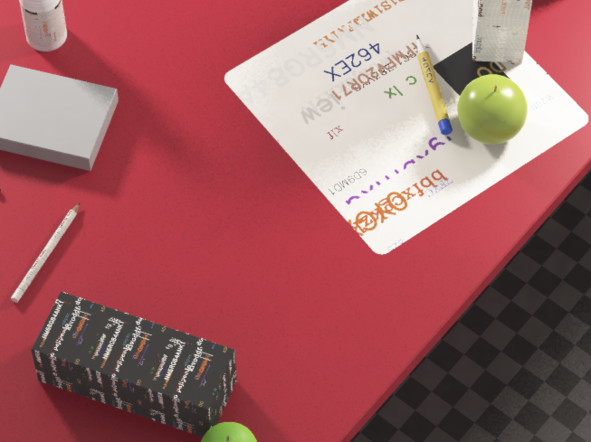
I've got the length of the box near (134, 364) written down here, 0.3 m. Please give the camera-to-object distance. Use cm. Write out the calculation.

Actual size = 30.0 cm, as given
Opposite edges: (40, 332), (228, 396)
Size in pixels = √((228 − 40)² + (396 − 332)²) = 199 px
Focal length ≈ 2040 px
Distance = focal length × actual size ÷ size in pixels = 2040 × 30.0 ÷ 199 = 307.5 cm
